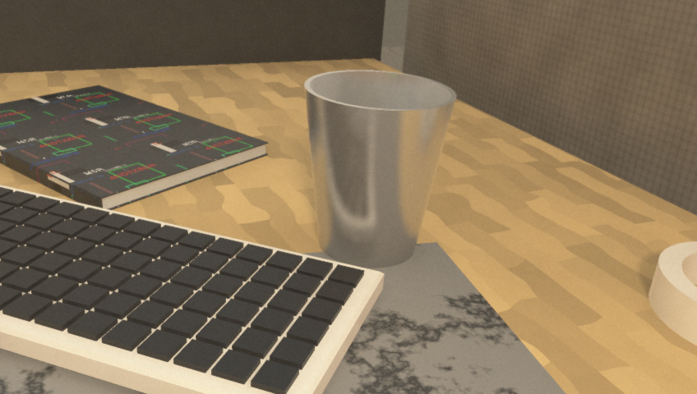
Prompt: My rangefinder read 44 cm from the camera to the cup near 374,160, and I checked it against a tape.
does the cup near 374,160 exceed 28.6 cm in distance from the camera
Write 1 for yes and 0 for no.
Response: 1

